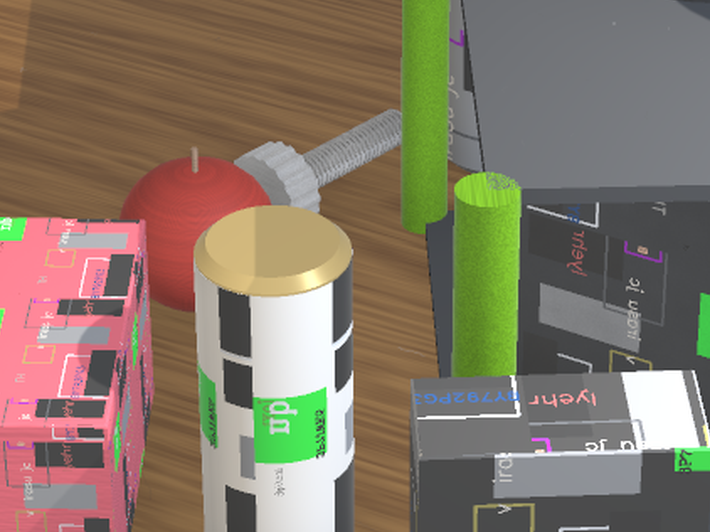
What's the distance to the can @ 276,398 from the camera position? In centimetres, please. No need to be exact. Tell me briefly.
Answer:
101 cm.
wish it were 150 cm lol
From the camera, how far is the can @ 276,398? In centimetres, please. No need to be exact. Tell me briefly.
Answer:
The depth is 101 cm.
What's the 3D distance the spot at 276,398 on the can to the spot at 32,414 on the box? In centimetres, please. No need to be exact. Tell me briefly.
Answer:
It comes to 8 cm.
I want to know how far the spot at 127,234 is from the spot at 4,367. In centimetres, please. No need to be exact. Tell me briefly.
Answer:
Around 9 cm.
